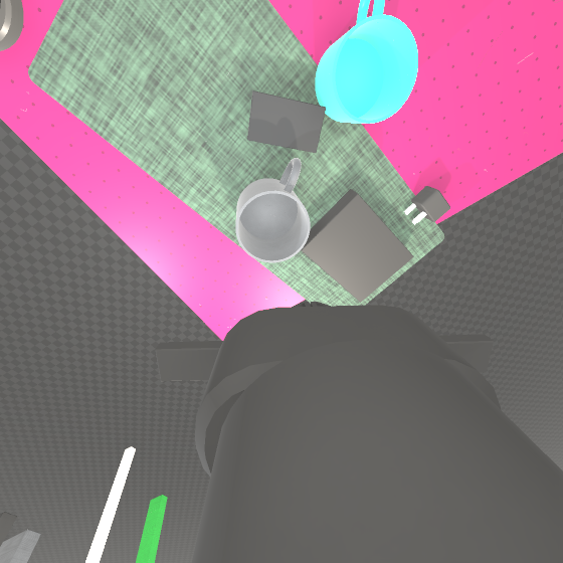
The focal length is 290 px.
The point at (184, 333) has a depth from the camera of 135.3 centimetres.
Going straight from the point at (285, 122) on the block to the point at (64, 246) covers 112.3 centimetres.
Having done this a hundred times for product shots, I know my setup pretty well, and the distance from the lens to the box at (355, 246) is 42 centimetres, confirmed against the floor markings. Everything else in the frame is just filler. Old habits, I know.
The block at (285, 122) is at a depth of 33.4 centimetres.
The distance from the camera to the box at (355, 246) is 42 centimetres.
